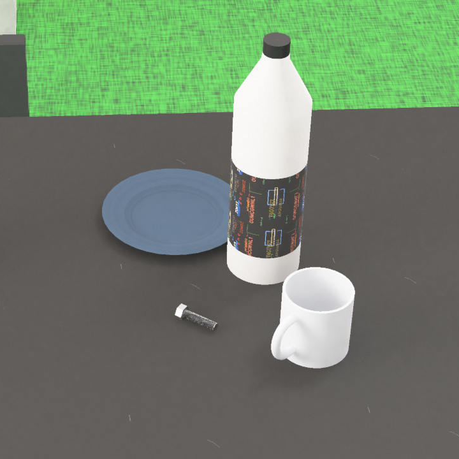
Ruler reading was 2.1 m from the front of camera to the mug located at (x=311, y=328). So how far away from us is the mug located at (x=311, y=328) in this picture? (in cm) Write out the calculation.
Distance = 210.0 cm, as given
So the depth is 210.0 cm.
